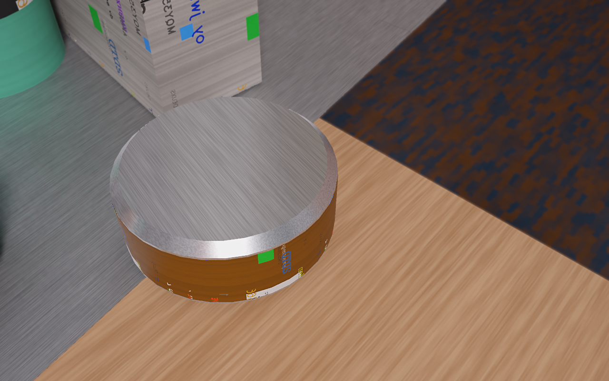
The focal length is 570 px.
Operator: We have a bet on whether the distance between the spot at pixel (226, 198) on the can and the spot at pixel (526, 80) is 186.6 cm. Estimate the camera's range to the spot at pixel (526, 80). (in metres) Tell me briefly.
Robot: Close to 1.751 m.
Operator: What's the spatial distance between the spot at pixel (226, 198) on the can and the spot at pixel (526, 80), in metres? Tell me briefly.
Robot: Estimated: 1.74 m.
